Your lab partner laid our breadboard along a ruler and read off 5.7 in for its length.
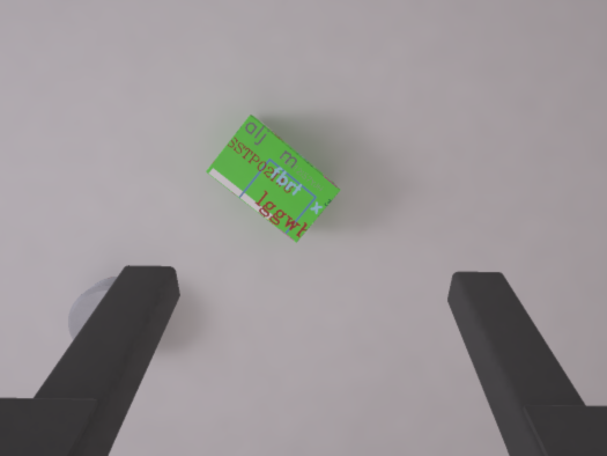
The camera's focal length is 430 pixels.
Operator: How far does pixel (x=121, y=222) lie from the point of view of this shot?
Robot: 17.5 in
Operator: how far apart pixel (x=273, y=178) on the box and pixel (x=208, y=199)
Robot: 3.6 in
